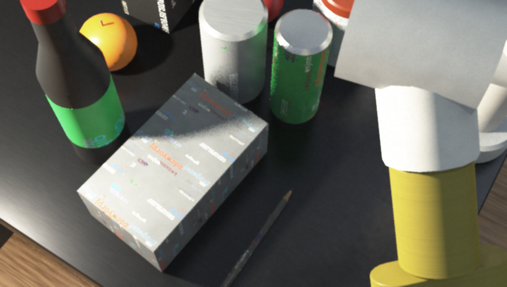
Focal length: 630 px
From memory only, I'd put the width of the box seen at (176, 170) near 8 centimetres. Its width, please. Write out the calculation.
Depth ≈ 61.0 cm
Edges: (136, 131), (220, 204)
Apparent size = √((220 - 136)² + (204 - 131)²) = 111 px
Physical size = depth · apparent size / focal length = 61.0 · 111 / 630 = 10.7 cm
